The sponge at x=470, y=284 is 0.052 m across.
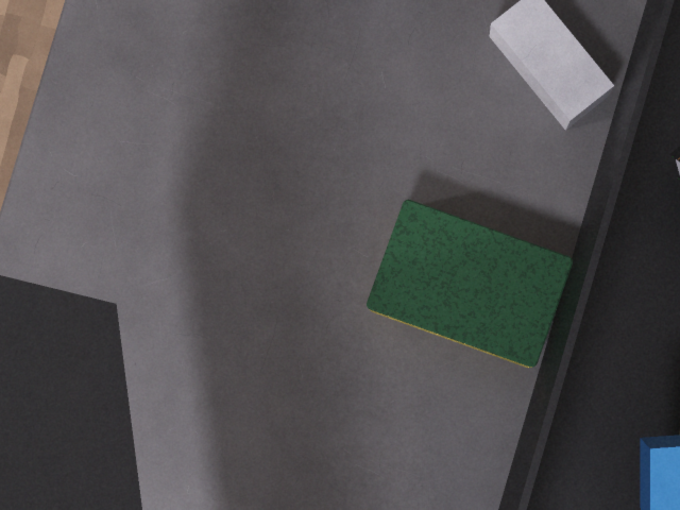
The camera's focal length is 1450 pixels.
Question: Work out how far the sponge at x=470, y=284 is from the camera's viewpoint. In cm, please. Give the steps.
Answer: Physical size = 5.2 cm (as stated)
Edges: (449, 339), (489, 228)
Size in the image = √((489 − 449)² + (339 − 228)²) = 118 px
Depth = focal length × physical size ÷ size in the image = 1450 × 5.2 ÷ 118 = 63.9 cm
